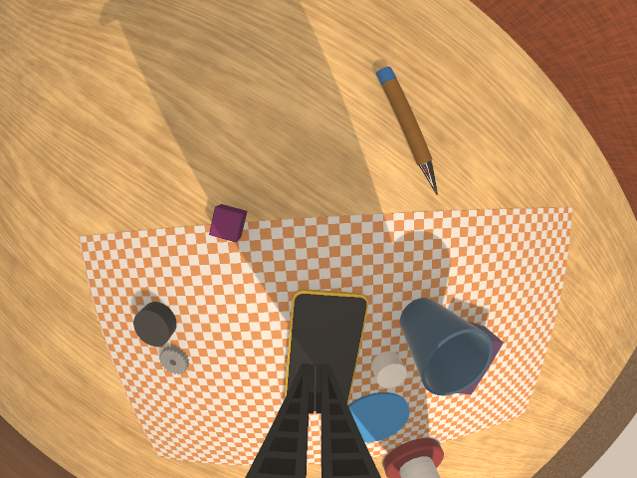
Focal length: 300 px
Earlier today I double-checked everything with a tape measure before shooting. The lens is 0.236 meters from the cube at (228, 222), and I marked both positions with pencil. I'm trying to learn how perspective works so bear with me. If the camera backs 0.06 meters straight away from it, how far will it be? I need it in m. 0.296 meters.
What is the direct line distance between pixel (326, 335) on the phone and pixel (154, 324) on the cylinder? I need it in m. Approximately 0.17 meters.
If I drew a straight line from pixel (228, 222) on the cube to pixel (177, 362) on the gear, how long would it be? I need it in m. Approximately 0.17 meters.
